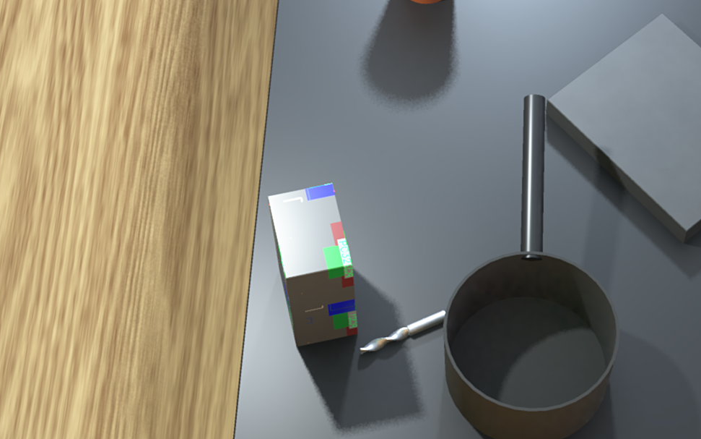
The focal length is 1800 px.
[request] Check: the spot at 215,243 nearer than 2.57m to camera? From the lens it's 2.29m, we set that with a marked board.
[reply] Yep.
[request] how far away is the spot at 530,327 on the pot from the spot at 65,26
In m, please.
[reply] The 3D distance between the spot at 530,327 on the pot and the spot at 65,26 comes to 1.14m.
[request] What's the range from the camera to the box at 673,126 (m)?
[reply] The box at 673,126 has a depth from the camera of 1.59m.
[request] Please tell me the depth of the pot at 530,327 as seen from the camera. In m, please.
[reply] The camera is separated from the pot at 530,327 by 1.52m.
